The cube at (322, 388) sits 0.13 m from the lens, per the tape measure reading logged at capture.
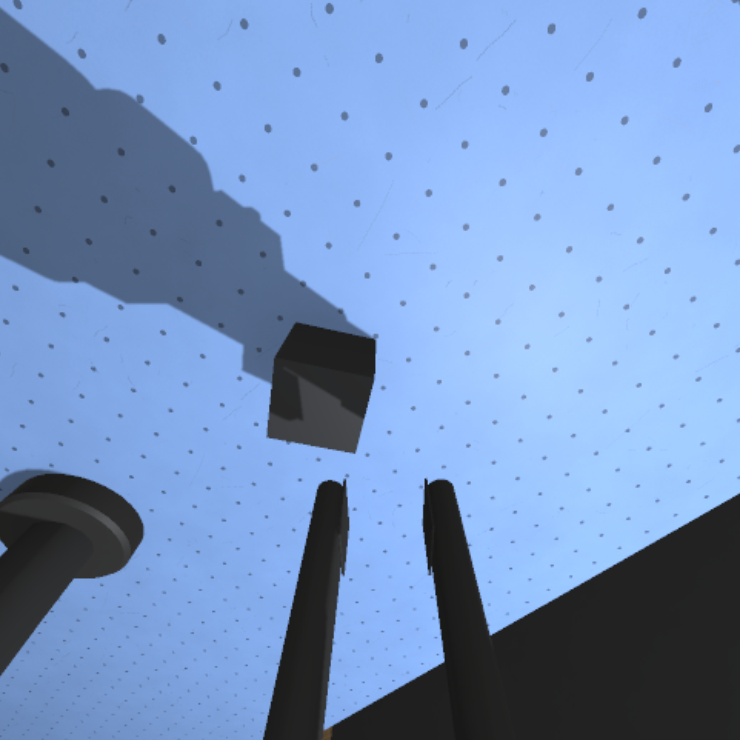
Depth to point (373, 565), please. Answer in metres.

0.23 m

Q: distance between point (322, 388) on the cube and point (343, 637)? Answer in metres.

0.24 m

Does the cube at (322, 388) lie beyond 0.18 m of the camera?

Nope

